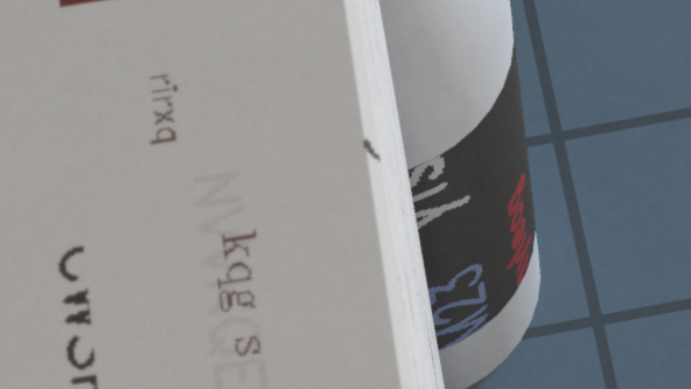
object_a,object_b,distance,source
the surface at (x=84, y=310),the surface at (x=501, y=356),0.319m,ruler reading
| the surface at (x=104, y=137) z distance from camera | 0.242m. |
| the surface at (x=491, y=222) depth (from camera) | 0.518m. |
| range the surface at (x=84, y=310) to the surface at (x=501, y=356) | 0.319m. |
